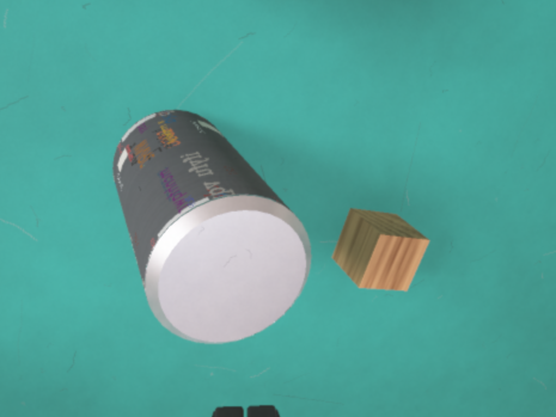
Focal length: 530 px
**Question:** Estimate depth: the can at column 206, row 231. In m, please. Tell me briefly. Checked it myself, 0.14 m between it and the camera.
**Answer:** No need to estimate: it's 0.14 m.

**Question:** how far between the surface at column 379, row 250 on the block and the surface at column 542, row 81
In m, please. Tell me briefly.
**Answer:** I get 0.125 m.

